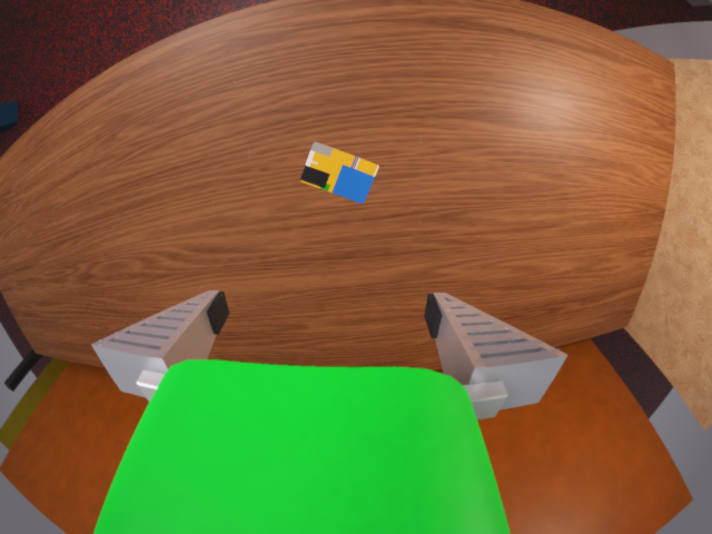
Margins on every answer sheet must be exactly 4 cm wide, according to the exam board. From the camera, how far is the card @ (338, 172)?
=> 35 cm
